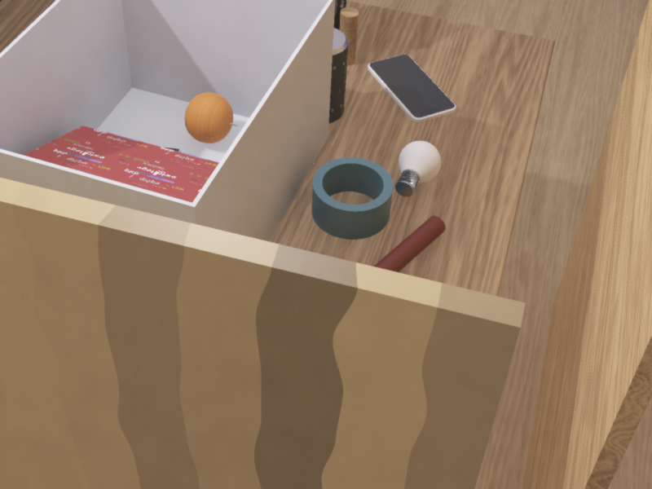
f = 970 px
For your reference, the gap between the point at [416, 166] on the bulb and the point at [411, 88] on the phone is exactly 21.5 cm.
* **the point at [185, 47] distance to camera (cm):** 130.6
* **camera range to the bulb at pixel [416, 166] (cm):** 123.3
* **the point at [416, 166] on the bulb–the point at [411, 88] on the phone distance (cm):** 21.5
